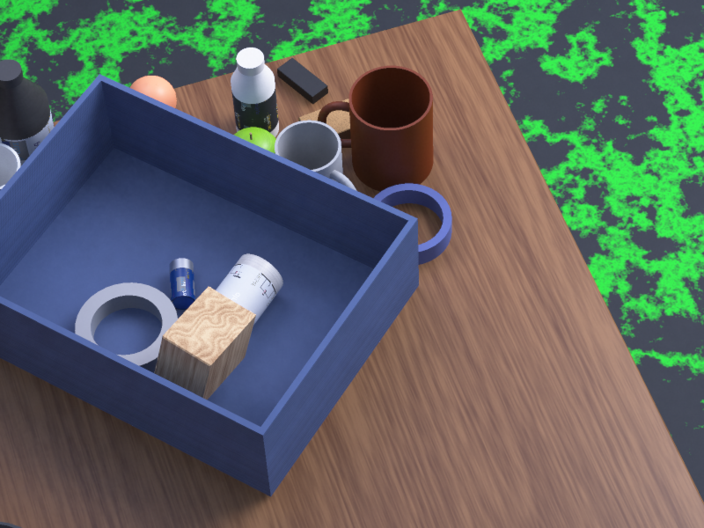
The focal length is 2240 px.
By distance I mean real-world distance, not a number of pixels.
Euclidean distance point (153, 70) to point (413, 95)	1.07m
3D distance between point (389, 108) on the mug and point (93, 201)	0.34m
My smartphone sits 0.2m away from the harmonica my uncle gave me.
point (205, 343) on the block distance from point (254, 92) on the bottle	0.35m
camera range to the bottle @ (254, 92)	2.46m
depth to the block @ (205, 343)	2.23m
